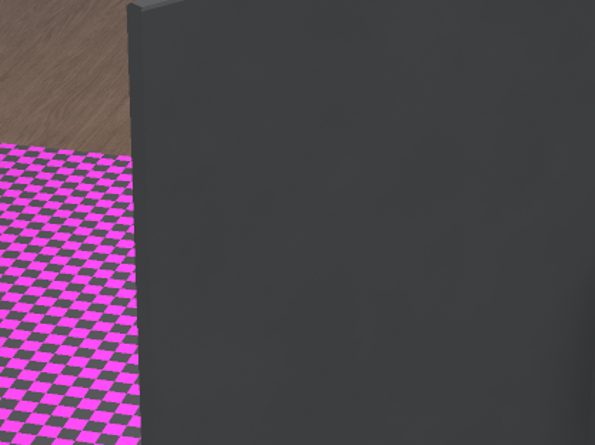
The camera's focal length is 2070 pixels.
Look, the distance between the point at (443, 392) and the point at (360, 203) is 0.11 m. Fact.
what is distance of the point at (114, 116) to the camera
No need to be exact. 3.49 m.
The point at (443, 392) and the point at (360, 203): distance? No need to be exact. I get 0.11 m.
